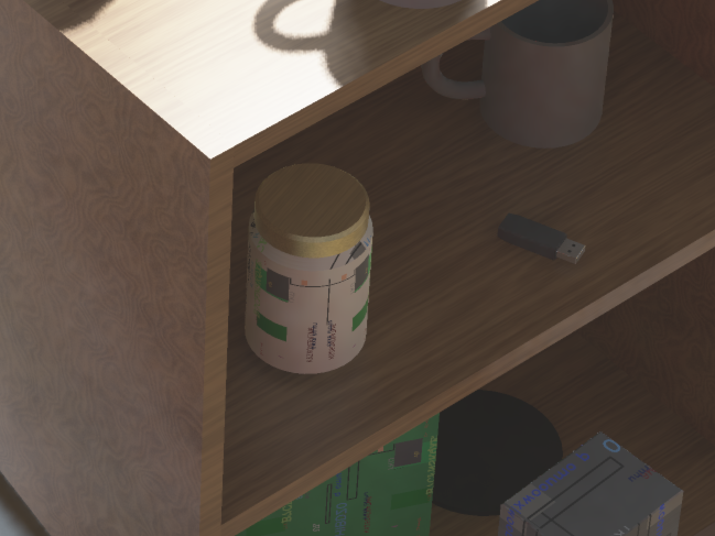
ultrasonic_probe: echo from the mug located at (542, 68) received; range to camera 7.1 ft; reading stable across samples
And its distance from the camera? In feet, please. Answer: 7.1 ft
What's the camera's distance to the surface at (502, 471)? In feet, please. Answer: 7.8 ft
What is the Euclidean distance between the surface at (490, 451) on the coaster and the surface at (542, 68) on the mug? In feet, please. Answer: 0.9 ft
